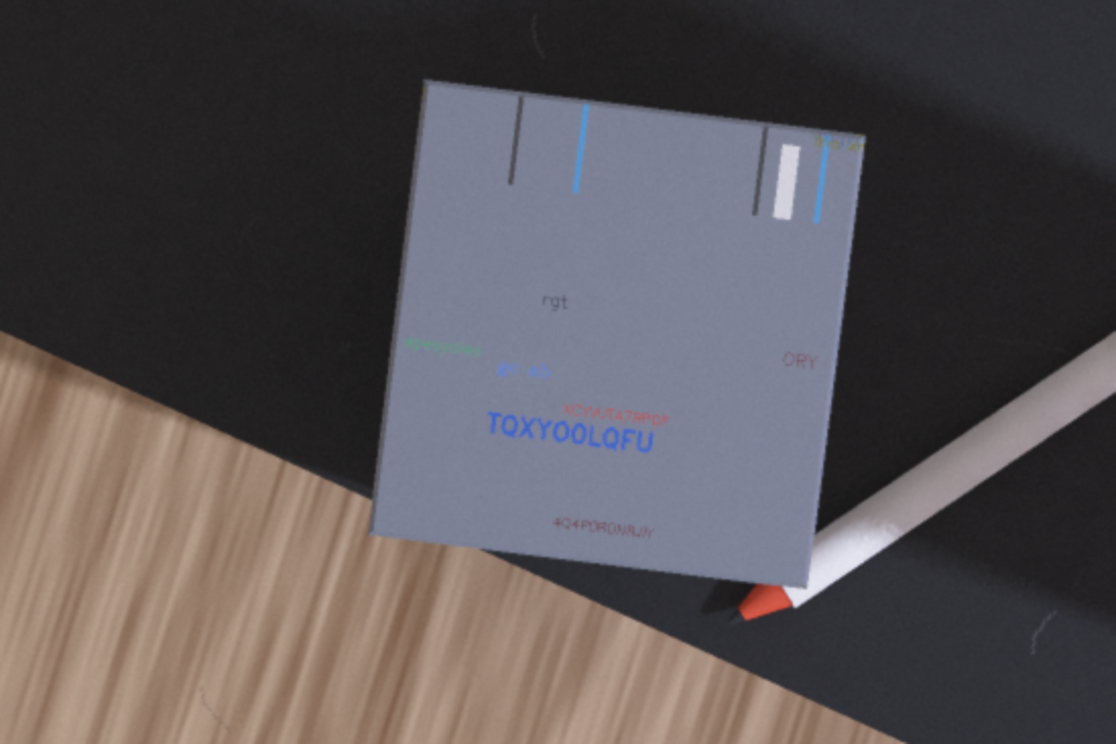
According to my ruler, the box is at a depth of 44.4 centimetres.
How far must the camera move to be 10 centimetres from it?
34.4 centimetres

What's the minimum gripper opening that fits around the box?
6.9 centimetres

